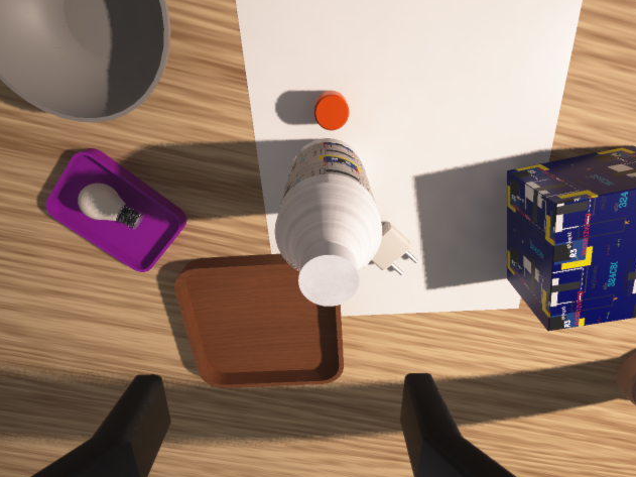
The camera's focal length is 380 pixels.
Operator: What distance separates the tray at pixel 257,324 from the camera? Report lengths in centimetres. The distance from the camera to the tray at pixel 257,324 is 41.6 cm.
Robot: 41.6 cm
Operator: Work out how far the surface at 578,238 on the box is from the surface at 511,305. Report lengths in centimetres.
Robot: 14.6 cm
